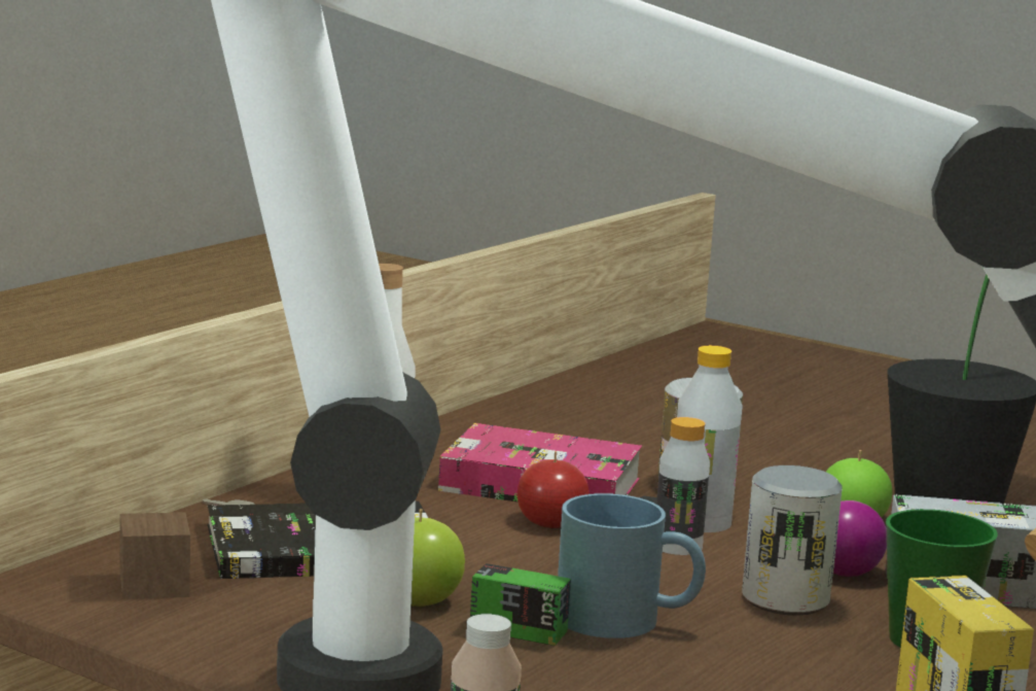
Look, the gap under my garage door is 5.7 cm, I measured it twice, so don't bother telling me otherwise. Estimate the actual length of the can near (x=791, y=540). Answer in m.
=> About 0.12 metres.
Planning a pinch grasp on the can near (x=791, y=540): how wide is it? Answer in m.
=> About 0.07 metres.
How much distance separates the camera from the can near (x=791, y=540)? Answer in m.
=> About 1.69 metres.
